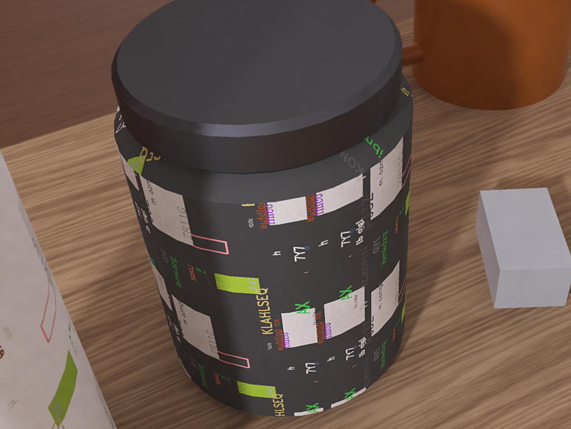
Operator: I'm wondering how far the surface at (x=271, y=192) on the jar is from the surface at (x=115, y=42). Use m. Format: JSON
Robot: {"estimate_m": 1.701}
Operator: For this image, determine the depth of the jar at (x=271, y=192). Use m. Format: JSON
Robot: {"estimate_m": 0.189}
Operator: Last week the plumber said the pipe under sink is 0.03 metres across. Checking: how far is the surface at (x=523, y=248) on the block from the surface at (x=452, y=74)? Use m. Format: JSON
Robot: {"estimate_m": 0.123}
